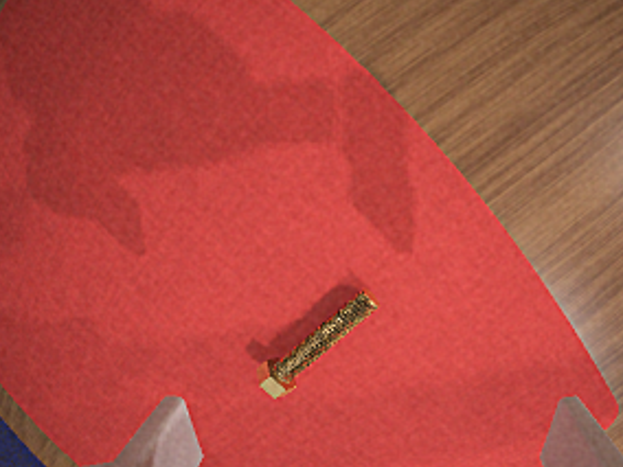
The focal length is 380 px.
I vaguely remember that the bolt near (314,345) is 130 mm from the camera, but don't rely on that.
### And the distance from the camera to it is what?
144 mm

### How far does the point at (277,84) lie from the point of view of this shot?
137 mm

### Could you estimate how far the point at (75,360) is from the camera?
186 mm

